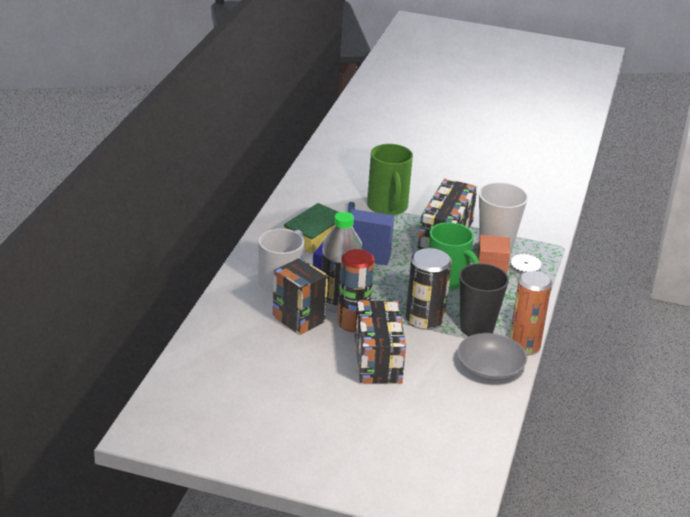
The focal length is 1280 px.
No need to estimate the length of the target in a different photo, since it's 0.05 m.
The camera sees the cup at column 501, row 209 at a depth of 2.25 m.
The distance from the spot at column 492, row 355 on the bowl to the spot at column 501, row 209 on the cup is 0.31 m.
